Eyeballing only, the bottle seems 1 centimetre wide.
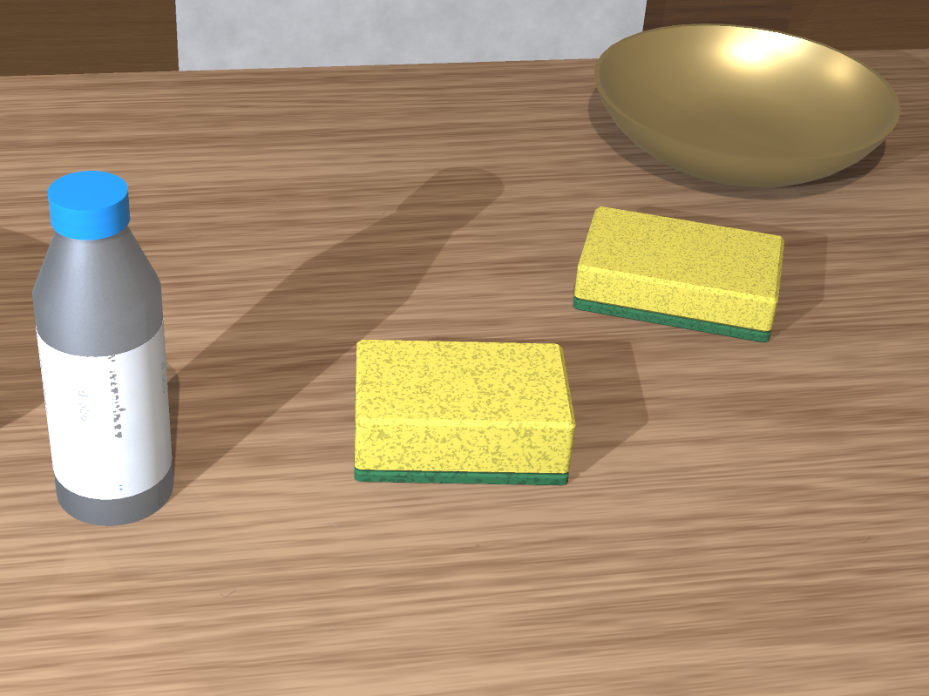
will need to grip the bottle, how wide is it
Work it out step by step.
Depth ≈ 61.1 cm
Edges: (39, 353), (164, 343)
Size in pixels = √((164 − 39)² + (353 − 343)²) = 125 px
Focal length ≈ 1530 px
Actual size = depth × size in pixels ÷ focal length = 61.1 × 125 ÷ 1530 = 5.0 cm
